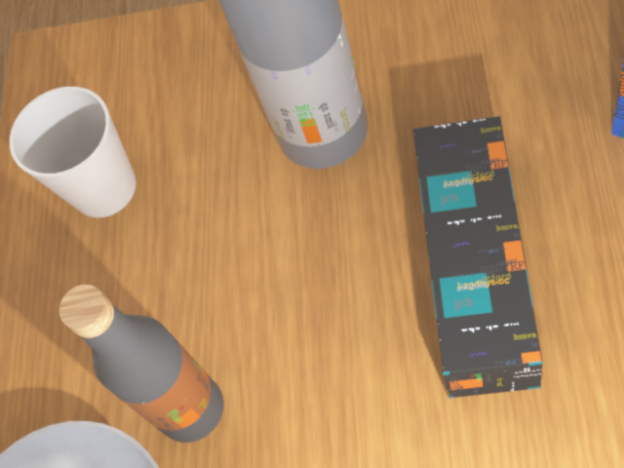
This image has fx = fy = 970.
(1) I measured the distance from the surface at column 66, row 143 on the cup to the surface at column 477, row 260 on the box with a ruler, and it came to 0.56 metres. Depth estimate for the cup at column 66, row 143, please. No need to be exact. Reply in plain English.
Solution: The camera depth at the cup at column 66, row 143 is 1.26 metres.
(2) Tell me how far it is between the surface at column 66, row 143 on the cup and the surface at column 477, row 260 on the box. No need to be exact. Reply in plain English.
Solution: The Euclidean distance from the surface at column 66, row 143 on the cup to the surface at column 477, row 260 on the box measures 0.56 metres.
